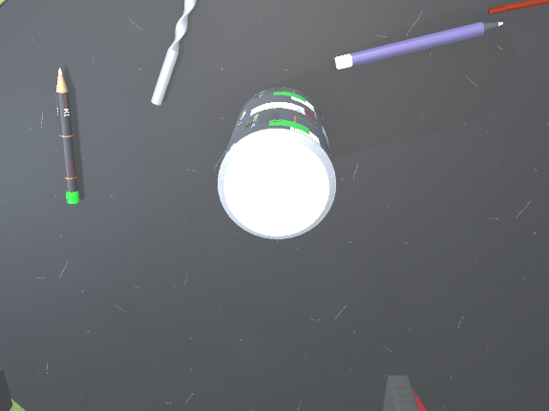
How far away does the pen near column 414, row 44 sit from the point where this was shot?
36.5 centimeters.
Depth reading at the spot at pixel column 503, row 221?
Estimated at 42.6 centimeters.
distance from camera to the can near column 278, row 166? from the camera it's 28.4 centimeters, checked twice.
28.4 centimeters from the camera.
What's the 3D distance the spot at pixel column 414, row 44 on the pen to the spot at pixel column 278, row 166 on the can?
I get 15.4 centimeters.
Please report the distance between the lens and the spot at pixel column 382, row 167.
41.1 centimeters.
